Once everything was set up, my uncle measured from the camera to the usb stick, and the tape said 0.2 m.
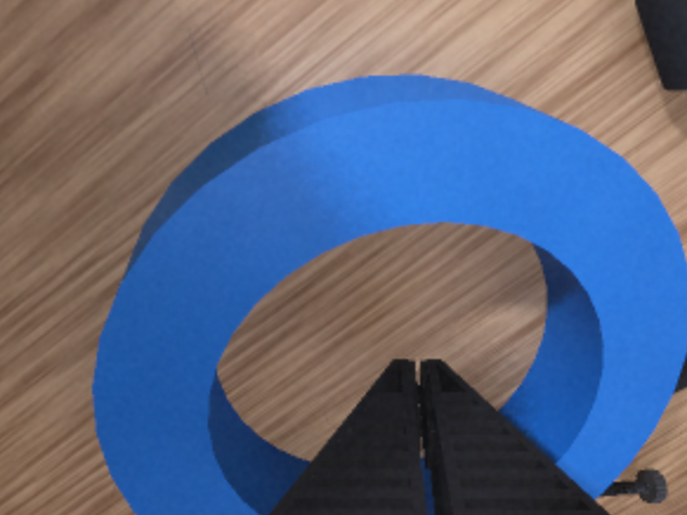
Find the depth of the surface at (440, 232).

Estimated at 0.12 m.

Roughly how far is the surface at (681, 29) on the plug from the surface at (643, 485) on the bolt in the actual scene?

That's roughly 0.12 m.

